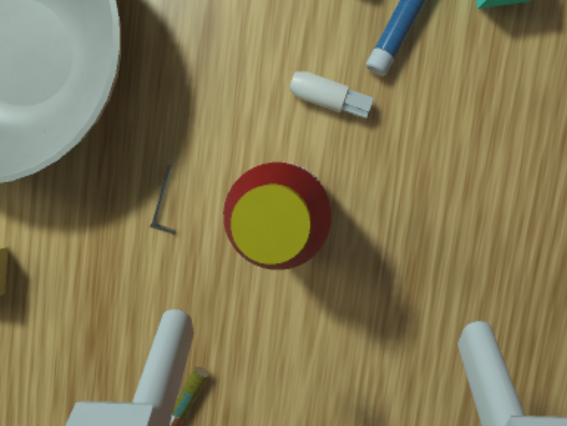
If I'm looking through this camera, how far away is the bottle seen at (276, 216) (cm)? 16.9 centimeters
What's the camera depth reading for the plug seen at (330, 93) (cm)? 24.7 centimeters
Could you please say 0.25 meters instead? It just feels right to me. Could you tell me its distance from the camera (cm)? 24.7 centimeters
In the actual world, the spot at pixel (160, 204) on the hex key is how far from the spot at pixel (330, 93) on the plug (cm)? 11.9 centimeters
